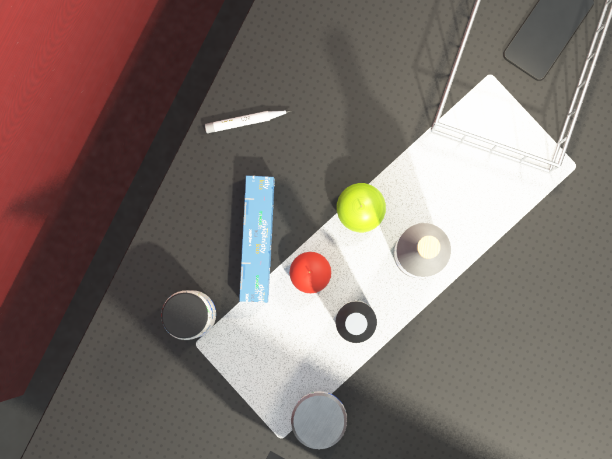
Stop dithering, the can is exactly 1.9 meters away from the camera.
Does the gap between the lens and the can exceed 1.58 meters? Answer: yes
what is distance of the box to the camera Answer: roughly 1.92 meters
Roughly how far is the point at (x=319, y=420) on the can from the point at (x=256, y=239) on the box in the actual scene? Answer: roughly 0.28 meters
